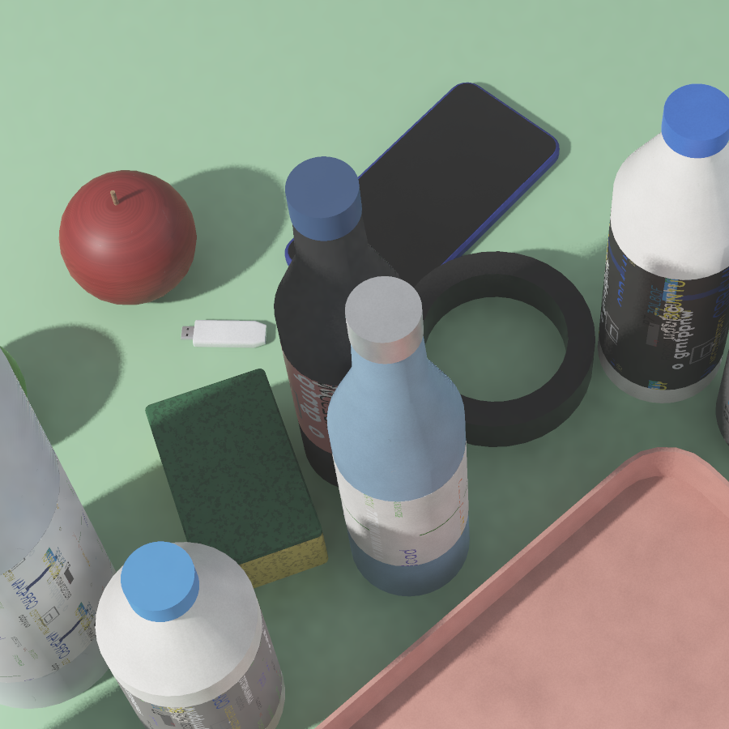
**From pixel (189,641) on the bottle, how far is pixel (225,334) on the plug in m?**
0.249 m

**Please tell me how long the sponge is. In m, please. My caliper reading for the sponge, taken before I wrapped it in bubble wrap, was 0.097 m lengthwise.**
0.097 m

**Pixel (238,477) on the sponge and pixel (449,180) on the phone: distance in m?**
0.21 m

